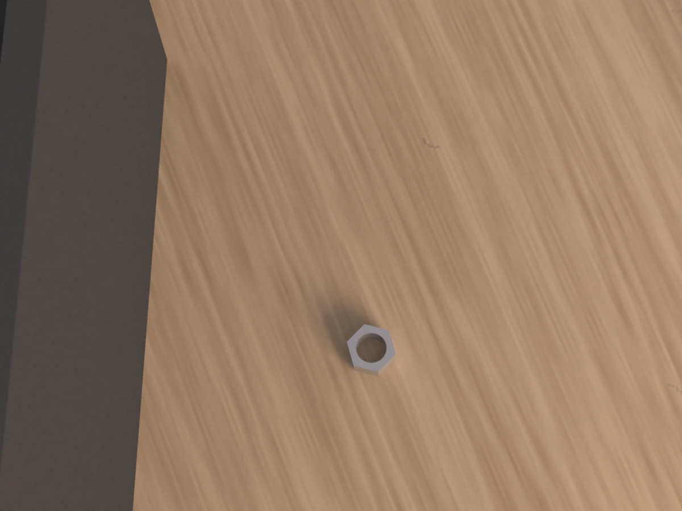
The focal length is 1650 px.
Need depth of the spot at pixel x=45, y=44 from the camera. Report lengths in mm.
335 mm
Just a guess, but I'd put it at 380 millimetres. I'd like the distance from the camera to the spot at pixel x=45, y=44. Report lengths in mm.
335 mm
